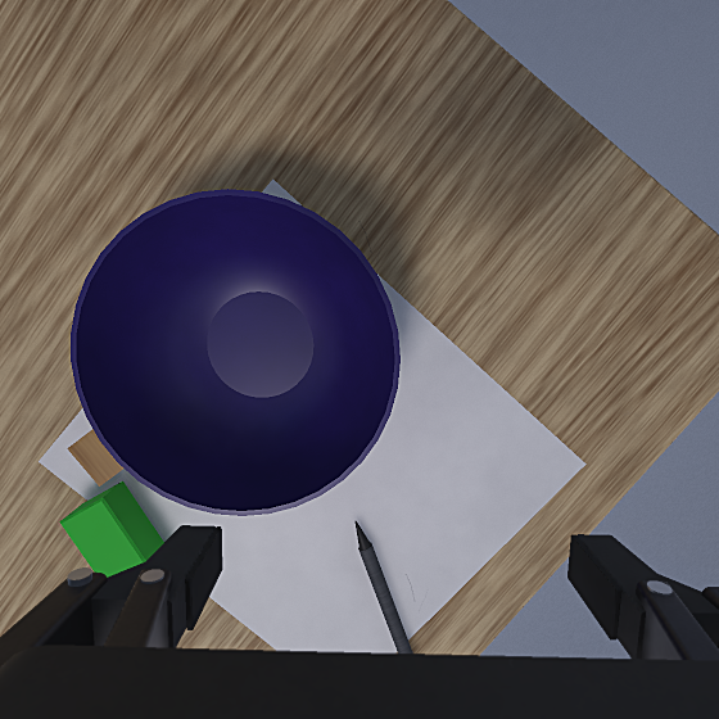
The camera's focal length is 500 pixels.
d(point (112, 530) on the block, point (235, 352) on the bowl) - 0.139 m.
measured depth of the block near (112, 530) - 0.324 m.
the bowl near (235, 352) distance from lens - 0.333 m.
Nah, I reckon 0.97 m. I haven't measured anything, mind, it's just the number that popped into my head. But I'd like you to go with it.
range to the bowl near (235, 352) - 0.333 m.
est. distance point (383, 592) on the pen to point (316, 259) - 0.233 m.
